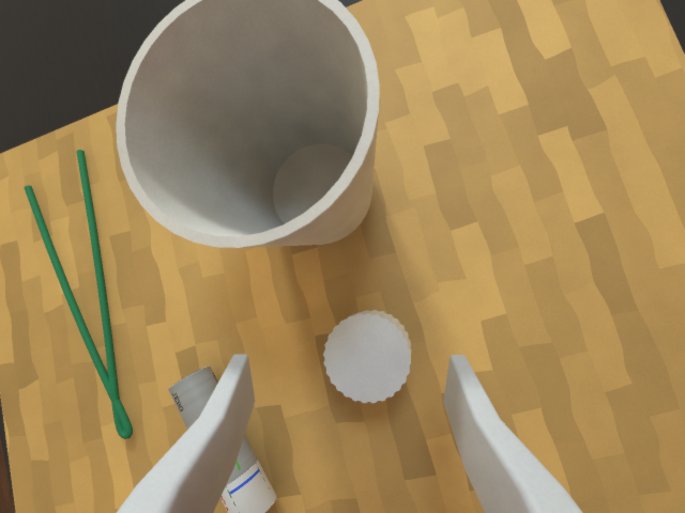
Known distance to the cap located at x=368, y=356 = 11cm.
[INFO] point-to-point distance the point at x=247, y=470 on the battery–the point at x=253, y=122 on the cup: 11.9cm
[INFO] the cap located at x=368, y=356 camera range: 11cm
